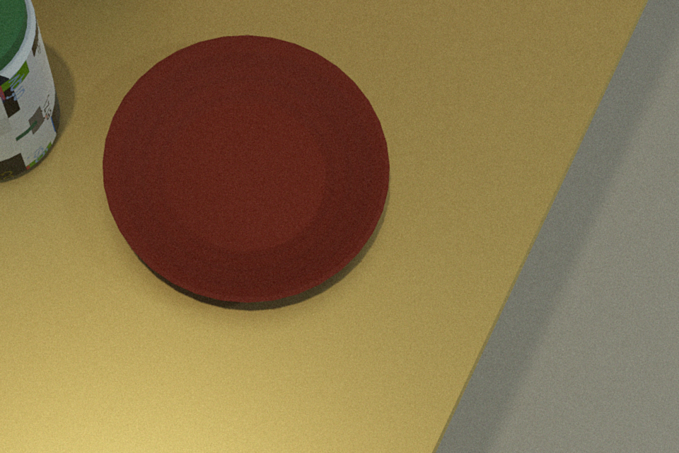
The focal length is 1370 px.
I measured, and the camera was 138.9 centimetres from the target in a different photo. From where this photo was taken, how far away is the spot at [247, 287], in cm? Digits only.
77.2

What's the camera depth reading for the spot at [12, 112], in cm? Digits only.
72.5

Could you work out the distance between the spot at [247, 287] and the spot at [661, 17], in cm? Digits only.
130.2

